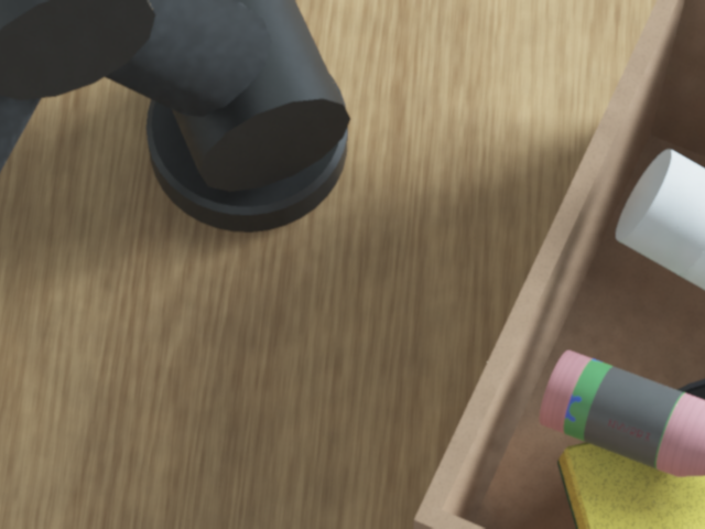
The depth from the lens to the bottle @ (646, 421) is 134 cm.
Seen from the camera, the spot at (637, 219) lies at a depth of 135 cm.
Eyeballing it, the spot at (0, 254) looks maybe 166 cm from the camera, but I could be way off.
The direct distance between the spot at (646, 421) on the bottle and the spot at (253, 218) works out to 35 cm.
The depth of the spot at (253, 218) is 158 cm.
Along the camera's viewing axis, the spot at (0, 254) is 159 cm out.
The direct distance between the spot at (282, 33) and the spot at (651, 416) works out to 35 cm.
